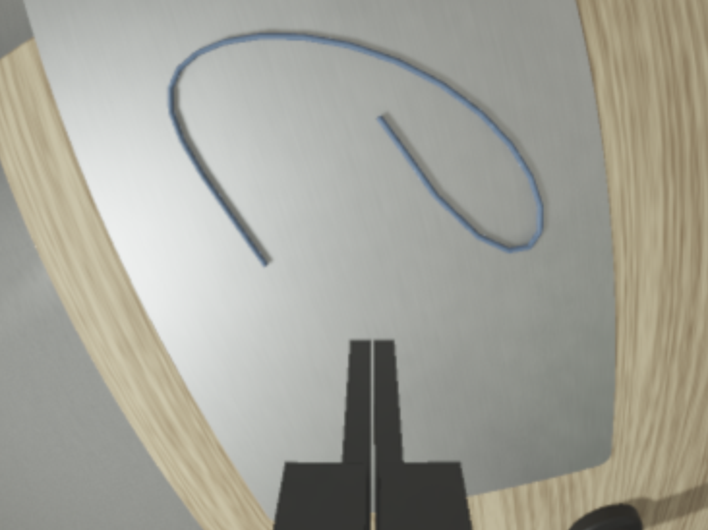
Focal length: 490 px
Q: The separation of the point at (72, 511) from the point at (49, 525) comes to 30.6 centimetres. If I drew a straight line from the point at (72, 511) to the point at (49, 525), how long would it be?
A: The answer is 30.6 centimetres.
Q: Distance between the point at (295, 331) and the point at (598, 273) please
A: 22.8 centimetres
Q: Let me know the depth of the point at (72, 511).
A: The camera is 183.7 centimetres from the point at (72, 511).
